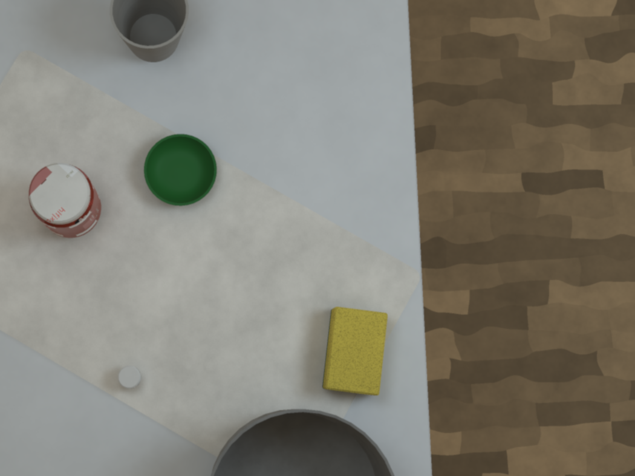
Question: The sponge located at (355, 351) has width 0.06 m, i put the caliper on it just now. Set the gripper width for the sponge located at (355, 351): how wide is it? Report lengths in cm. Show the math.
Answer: Real size = 6.0 cm, as given
Answer: 6.0 cm
